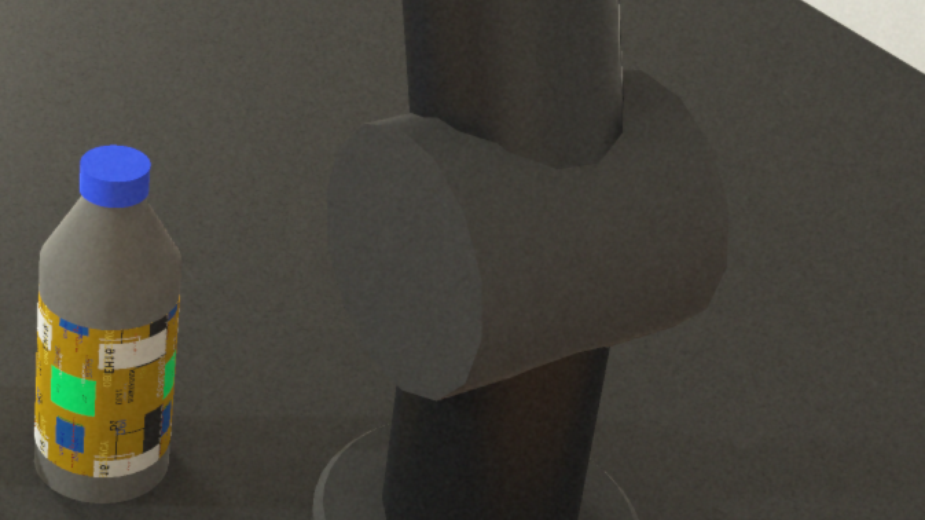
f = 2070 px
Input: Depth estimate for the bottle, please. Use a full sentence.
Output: The z-distance from the camera to the bottle is 0.893 metres.
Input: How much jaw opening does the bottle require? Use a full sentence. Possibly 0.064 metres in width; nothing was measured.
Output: In reality, the bottle is 0.061 metres wide.
